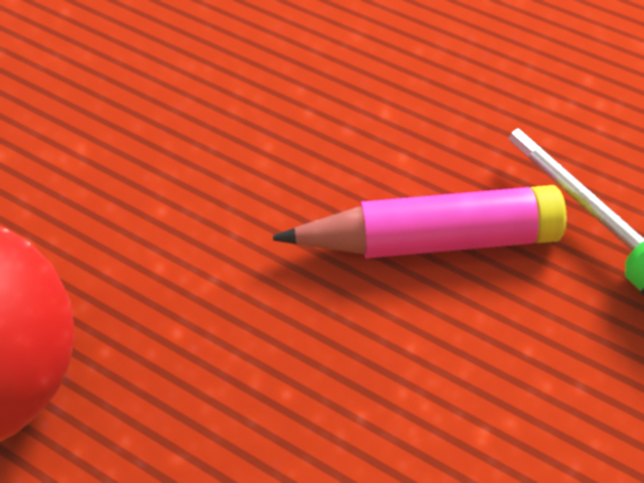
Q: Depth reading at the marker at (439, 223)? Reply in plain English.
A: Along the camera's viewing axis, the marker at (439, 223) is 0.26 meters out.
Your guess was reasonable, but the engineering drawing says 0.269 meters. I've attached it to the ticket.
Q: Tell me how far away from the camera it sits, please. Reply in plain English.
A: The z-distance from the camera to the marker at (439, 223) is 0.269 meters.
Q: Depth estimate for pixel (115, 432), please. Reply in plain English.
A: Pixel (115, 432) is at a depth of 0.251 meters.
